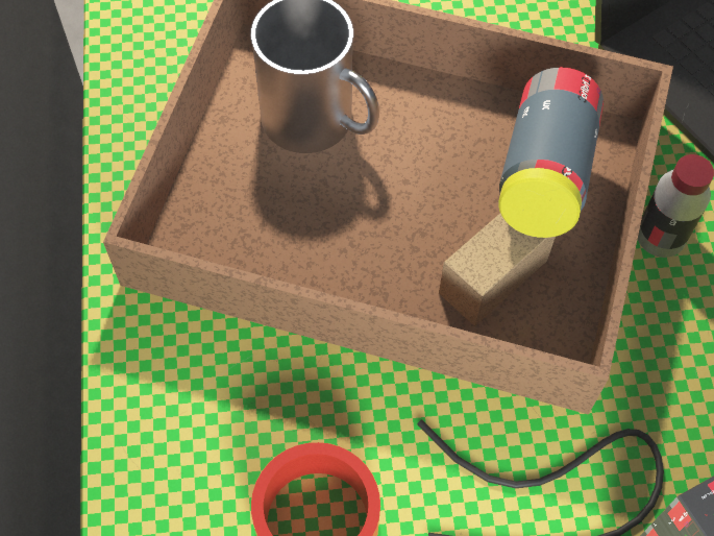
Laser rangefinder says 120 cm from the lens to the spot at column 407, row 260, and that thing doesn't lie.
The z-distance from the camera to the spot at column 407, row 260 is 120 cm.
